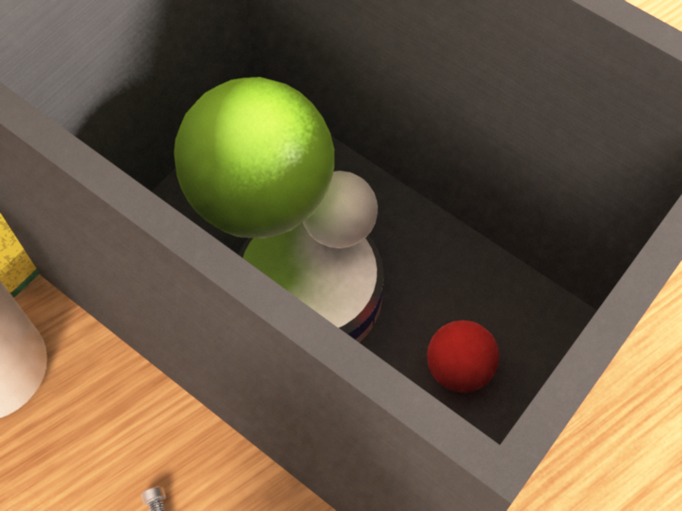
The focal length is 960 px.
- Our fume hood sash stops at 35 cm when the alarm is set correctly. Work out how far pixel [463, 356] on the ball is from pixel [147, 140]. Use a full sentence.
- Between pixel [463, 356] on the ball and pixel [147, 140], the distance is 22.3 cm.
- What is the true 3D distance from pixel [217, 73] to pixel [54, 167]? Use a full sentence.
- Pixel [217, 73] and pixel [54, 167] are 24.1 cm apart.
